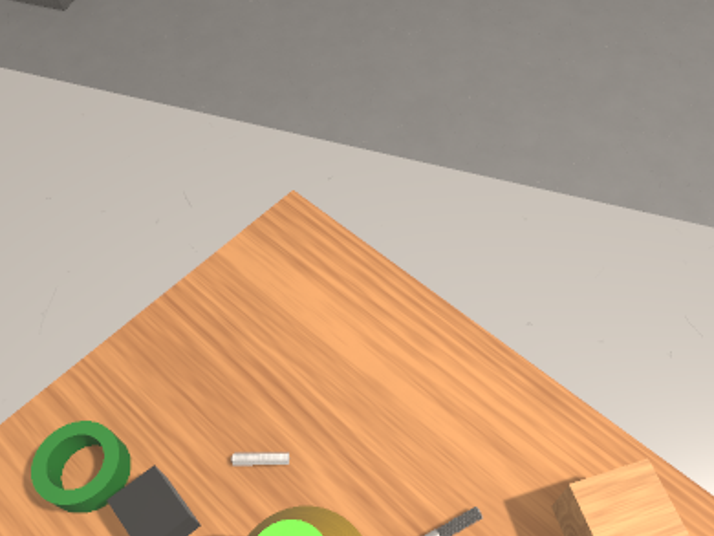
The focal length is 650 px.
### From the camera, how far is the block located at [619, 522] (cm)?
30.2 cm

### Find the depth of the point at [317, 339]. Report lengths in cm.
42 cm

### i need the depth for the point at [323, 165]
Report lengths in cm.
50.7 cm

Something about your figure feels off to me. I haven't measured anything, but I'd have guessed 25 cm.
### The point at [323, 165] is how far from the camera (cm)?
50.7 cm

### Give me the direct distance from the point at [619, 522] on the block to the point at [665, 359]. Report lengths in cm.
13.4 cm

